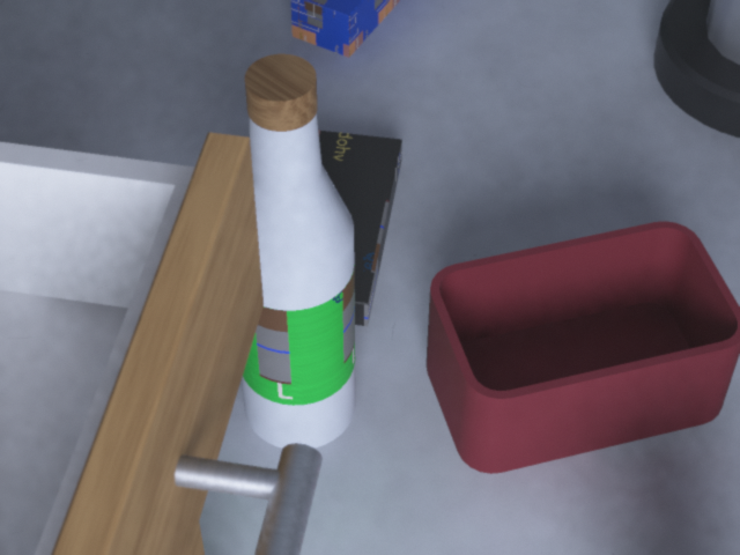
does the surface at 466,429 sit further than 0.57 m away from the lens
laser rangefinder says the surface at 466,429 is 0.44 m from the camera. nope
